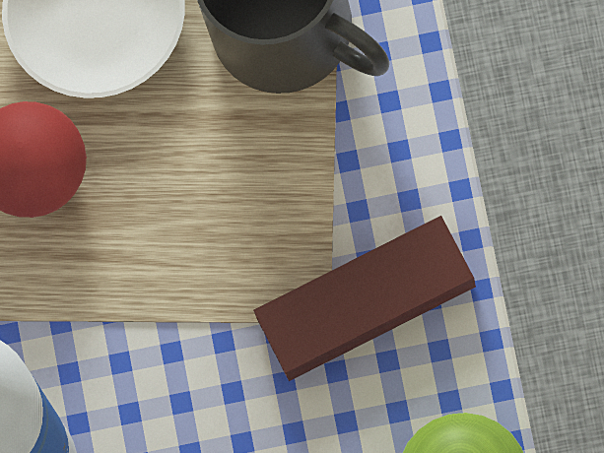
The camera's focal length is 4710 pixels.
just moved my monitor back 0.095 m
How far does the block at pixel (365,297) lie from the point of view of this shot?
2.67 m.
